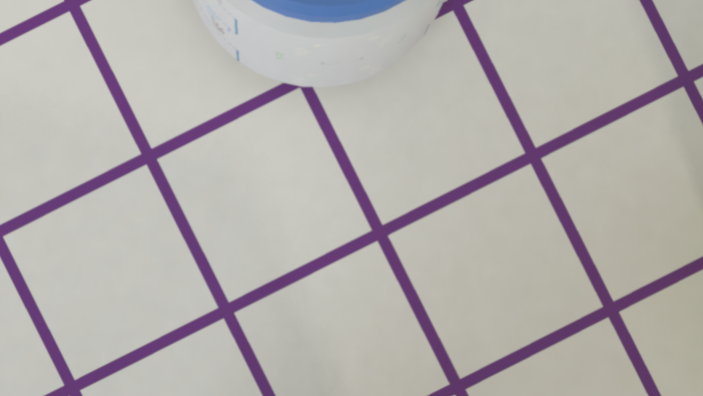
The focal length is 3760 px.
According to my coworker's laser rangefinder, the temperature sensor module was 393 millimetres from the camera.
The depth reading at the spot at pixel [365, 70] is 859 millimetres.
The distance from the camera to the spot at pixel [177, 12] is 889 millimetres.
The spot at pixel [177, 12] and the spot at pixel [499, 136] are 81 millimetres apart.
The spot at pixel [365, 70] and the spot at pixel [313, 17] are 111 millimetres apart.
